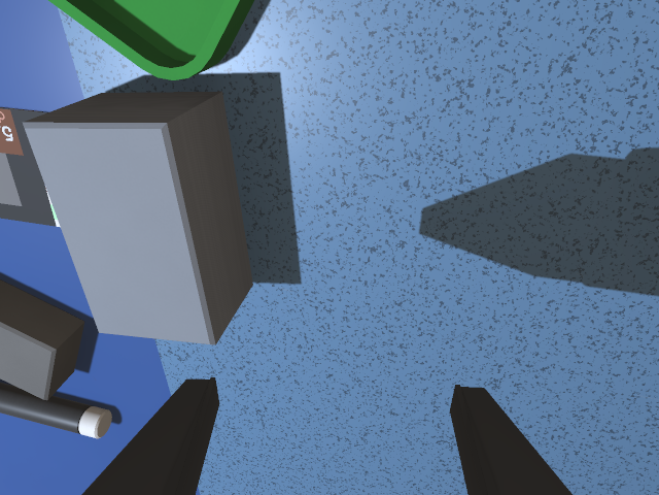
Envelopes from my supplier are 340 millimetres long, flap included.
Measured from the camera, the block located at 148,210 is 159 millimetres away.
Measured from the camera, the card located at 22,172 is 218 millimetres away.
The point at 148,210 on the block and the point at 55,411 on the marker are 191 millimetres apart.
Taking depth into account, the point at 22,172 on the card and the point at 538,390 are 247 millimetres apart.
